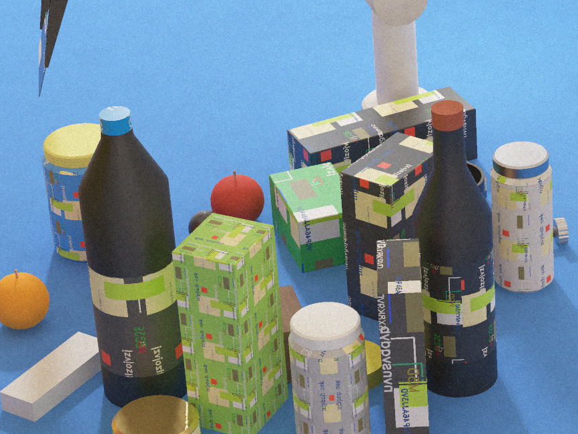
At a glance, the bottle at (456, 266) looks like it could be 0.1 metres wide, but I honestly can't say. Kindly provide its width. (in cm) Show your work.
Distance from the camera ≈ 238.2 cm
Edges: (419, 250), (493, 246)
Size in the image = √((493 − 419)² + (250 − 246)²) = 74 px
Focal length ≈ 2500 px
Actual size = distance from the camera × size in the image ÷ focal length = 238.2 × 74 ÷ 2500 = 7.1 cm
